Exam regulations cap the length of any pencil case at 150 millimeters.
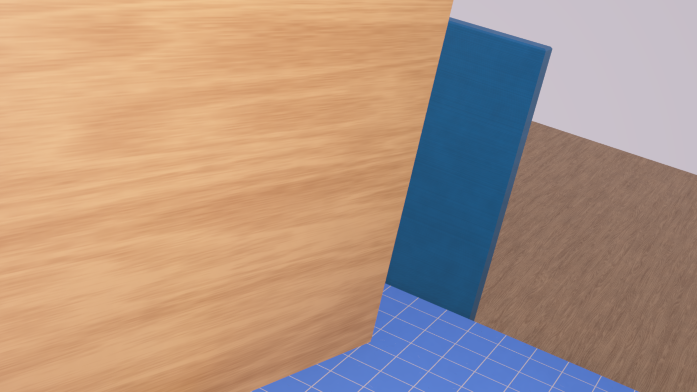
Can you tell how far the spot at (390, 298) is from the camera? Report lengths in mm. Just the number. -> 1216
